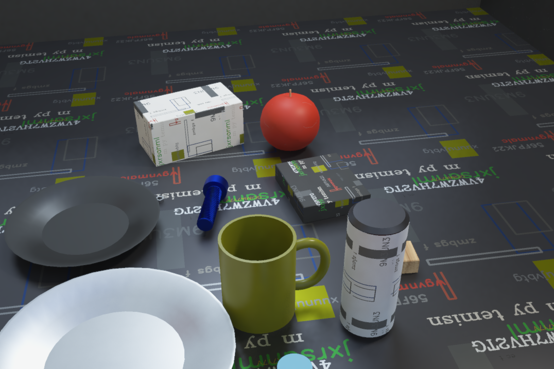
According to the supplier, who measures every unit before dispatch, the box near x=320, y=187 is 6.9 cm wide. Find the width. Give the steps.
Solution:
Actual size ≈ 6.9 cm, as given
So the width is 6.9 cm.
